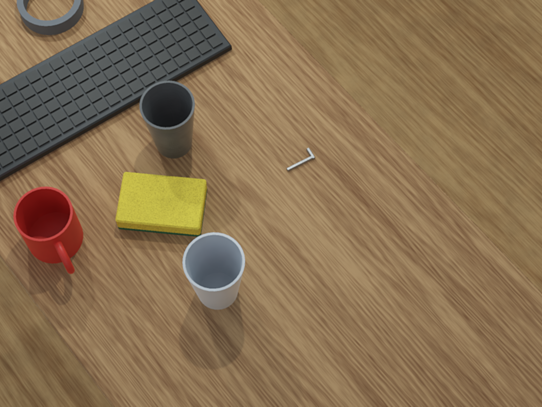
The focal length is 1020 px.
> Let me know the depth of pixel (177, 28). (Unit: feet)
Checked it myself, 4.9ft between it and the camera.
4.9ft
